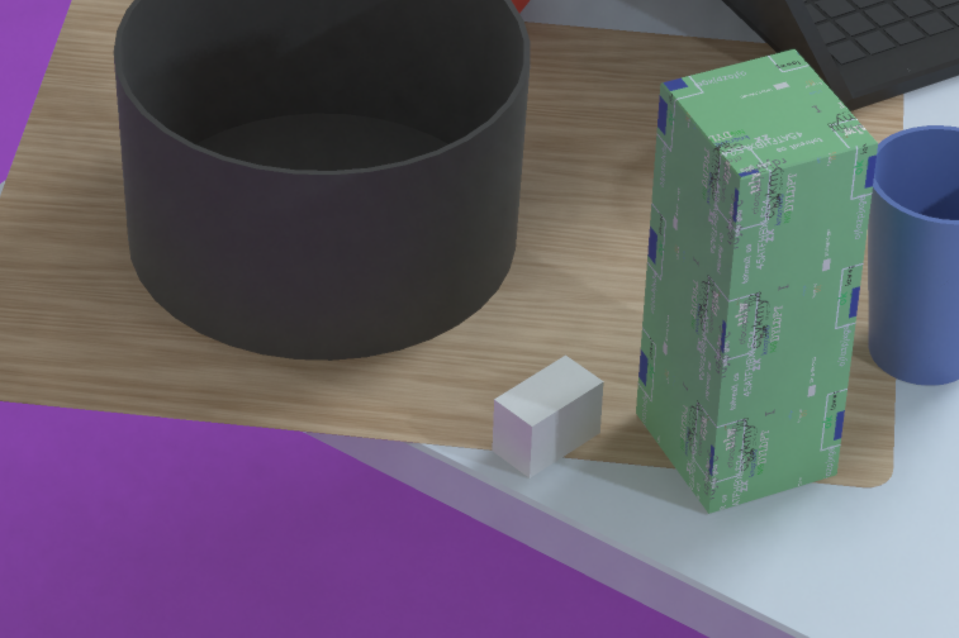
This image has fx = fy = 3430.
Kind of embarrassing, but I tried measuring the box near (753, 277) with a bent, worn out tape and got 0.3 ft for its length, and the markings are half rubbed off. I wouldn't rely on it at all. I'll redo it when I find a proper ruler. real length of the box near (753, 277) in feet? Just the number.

0.7

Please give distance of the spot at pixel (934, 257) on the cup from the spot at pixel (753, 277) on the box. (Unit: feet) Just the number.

0.4

